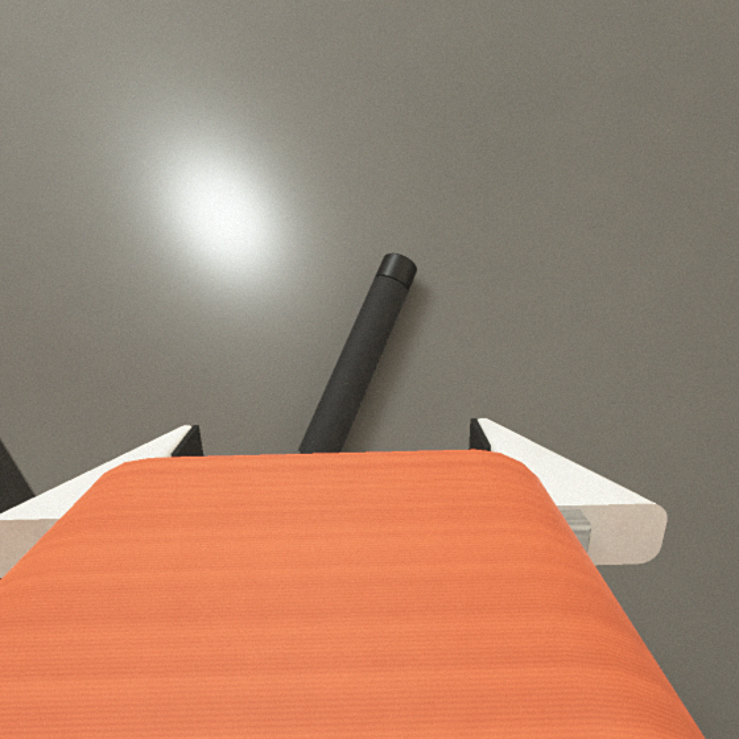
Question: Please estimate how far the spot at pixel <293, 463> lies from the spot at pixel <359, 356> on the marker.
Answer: ~14.5 centimeters.

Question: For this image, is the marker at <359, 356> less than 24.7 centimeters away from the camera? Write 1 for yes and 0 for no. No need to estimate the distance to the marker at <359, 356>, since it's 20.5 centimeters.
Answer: 1.

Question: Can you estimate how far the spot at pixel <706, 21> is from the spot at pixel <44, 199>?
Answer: ~38.2 centimeters.

